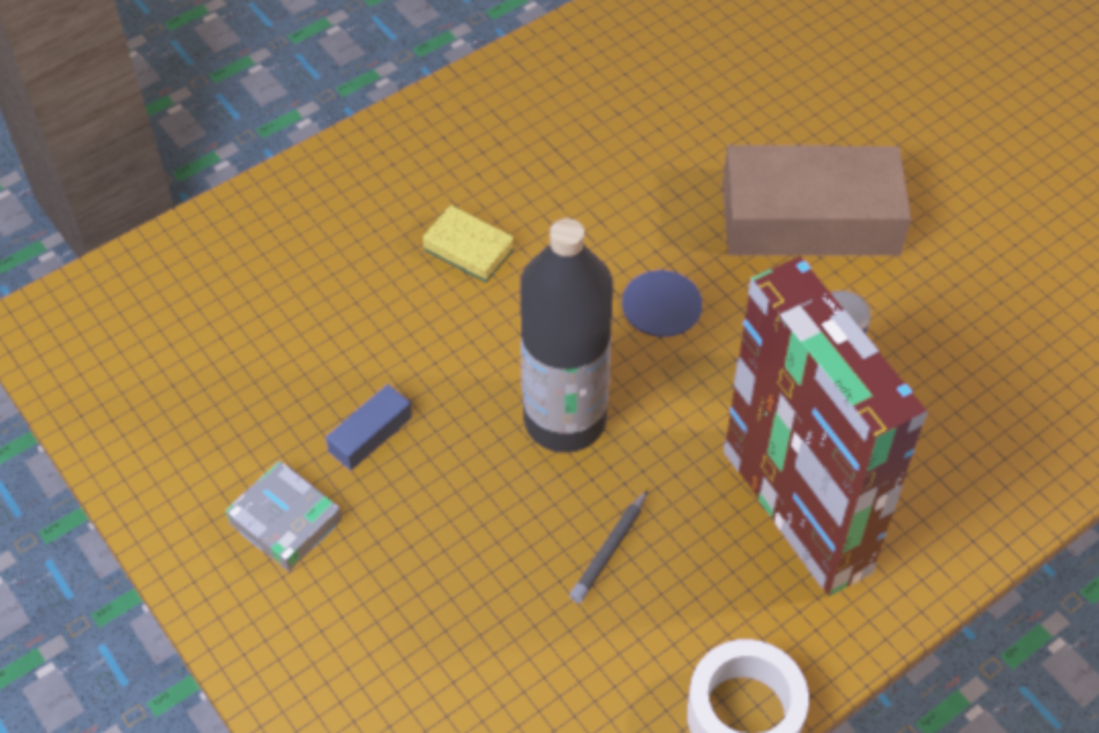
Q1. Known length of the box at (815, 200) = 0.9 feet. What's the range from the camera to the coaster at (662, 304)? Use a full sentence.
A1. Measured from the camera, the coaster at (662, 304) is 8.2 feet away.

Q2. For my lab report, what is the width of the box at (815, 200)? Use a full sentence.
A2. The span of the box at (815, 200) from edge to edge is 0.5 feet.

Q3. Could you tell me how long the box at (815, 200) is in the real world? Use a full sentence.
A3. The true length of the box at (815, 200), not its pixel size, is 0.9 feet.

